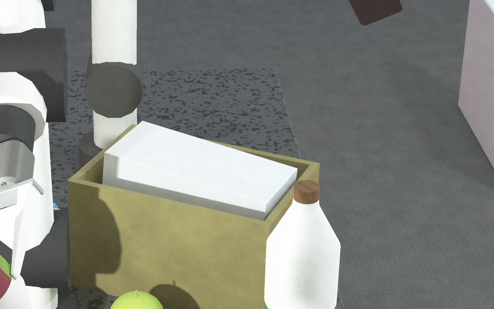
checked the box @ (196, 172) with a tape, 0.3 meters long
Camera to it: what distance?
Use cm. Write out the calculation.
True span ~ 30.0 cm, as given
Opposite edges: (108, 149), (288, 190)
Span in pixels = sqrt((288 - 108)**2 + (190 - 149)**2) = 185 px
Focal length ~ 1310 px
Distance from the camera = focal length * true span / span in pixels = 1310 * 30.0 / 185 = 212.4 cm
